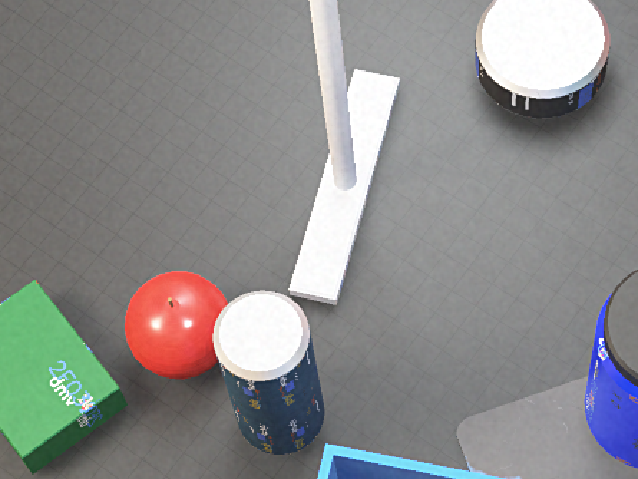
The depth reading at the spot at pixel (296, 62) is 127.8 centimetres.
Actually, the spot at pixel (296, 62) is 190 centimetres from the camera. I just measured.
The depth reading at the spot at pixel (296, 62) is 190 centimetres.
